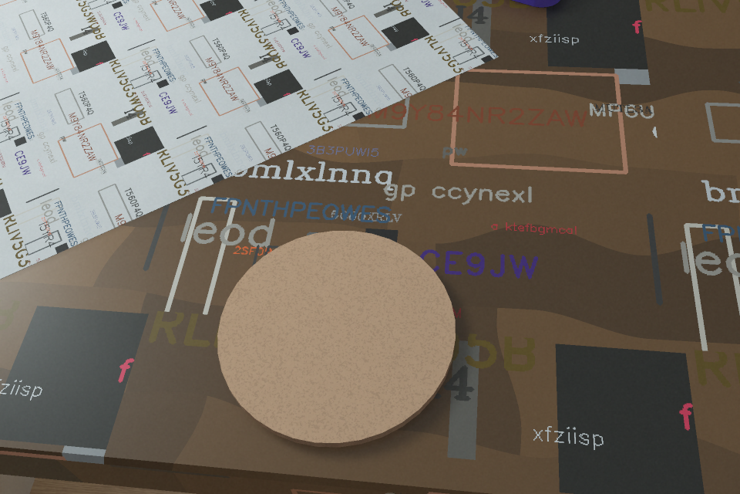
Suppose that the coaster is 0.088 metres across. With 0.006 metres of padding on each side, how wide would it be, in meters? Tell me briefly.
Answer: It works out to 0.1 metres.
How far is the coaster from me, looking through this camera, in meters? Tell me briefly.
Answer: The depth is 0.28 metres.
